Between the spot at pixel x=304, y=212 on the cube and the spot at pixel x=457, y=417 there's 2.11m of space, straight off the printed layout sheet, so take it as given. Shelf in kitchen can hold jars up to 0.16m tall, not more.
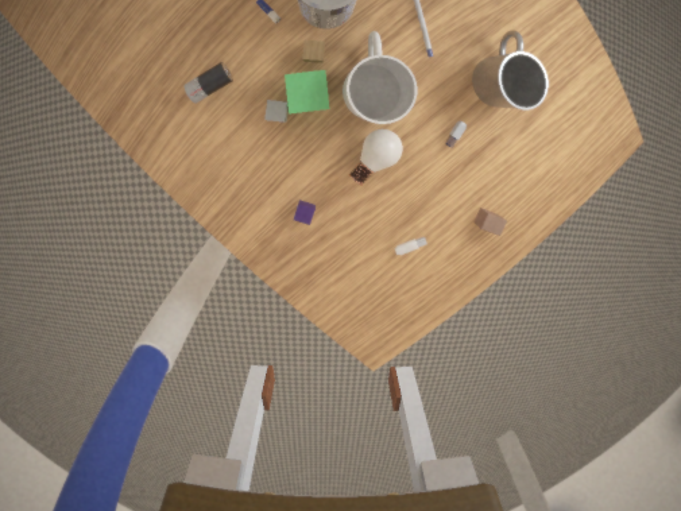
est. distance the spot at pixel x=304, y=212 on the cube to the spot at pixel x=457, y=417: 2.11m.
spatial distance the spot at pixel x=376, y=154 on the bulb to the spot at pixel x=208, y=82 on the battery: 0.24m.
